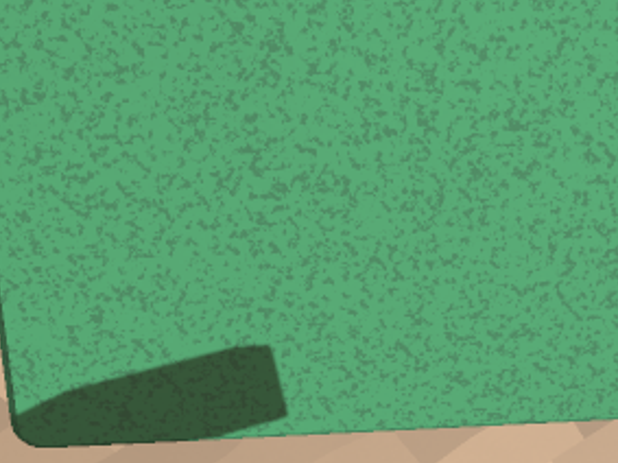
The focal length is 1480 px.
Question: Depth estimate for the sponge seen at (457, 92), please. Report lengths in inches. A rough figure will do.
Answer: Approximately 6 in

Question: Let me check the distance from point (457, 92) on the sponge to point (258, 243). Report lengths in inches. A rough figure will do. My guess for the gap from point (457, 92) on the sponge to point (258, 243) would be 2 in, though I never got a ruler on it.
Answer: Approximately 1 in

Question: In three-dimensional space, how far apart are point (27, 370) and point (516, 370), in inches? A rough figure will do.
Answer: Approximately 2 in

